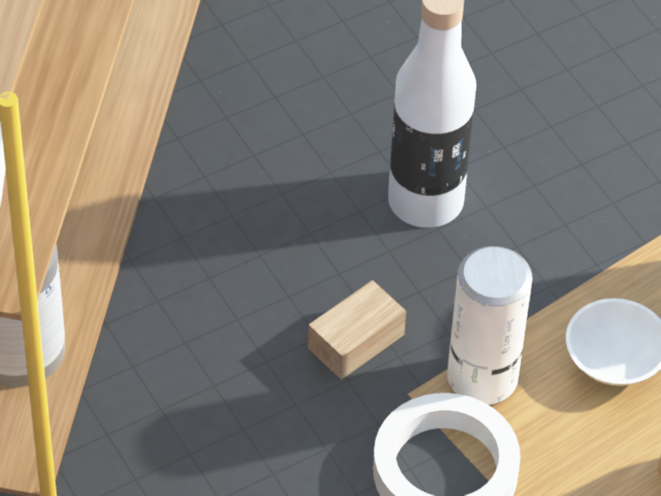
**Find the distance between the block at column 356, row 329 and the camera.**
7 feet from the camera.

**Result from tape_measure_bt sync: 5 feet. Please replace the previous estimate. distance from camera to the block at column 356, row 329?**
The camera is 5 feet from the block at column 356, row 329.

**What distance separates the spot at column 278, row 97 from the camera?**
5 feet from the camera.

